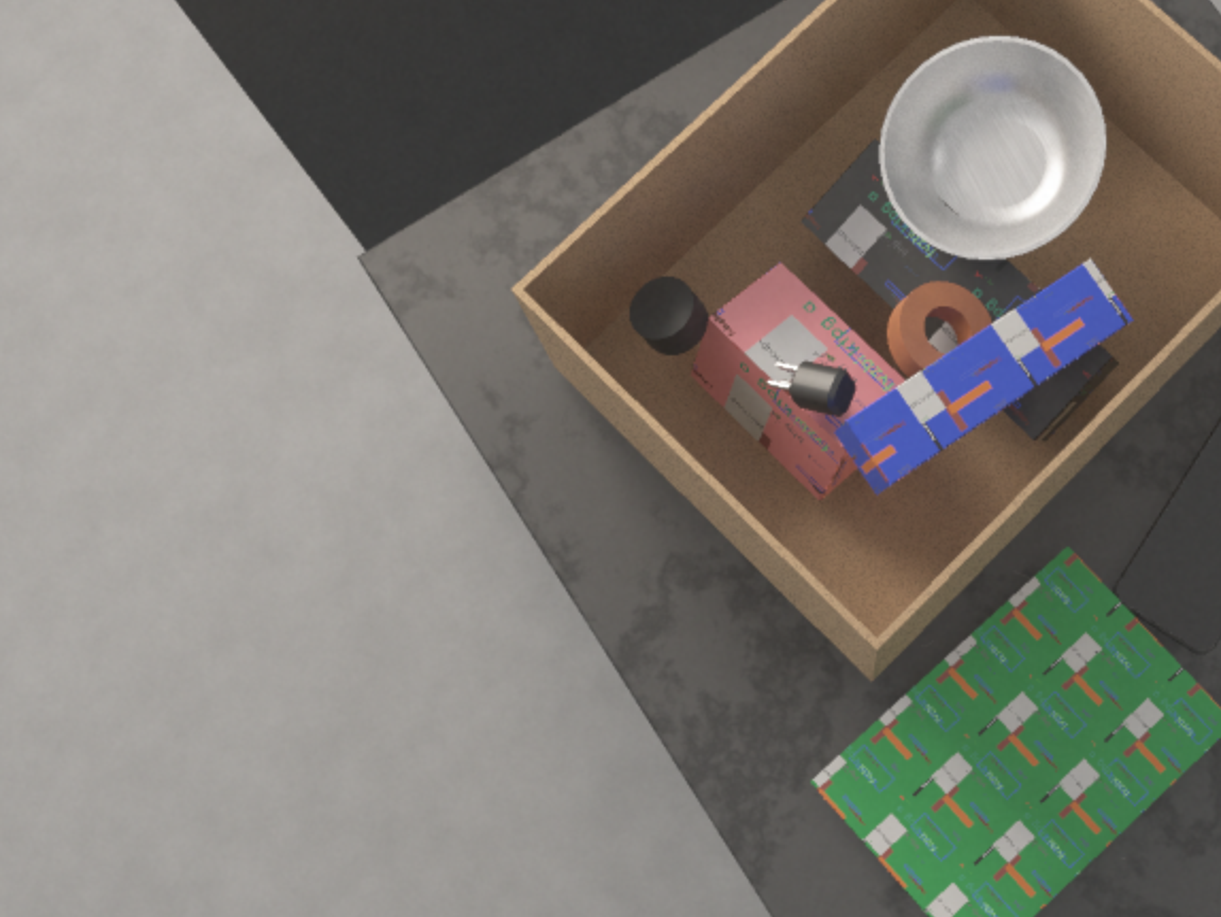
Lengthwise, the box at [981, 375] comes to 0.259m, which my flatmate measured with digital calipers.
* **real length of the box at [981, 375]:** 0.259m.
